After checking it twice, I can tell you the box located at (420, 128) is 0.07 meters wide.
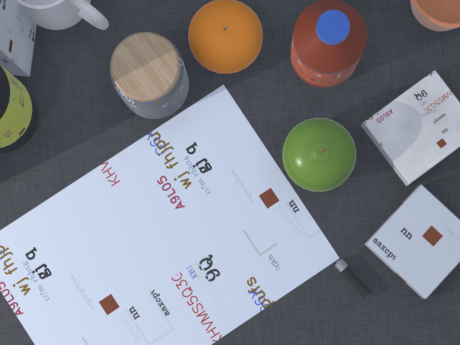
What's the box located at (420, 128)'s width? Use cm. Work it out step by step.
Physical span = 7.0 cm (given)
No estimate is needed, so the answer is 7.0 cm.
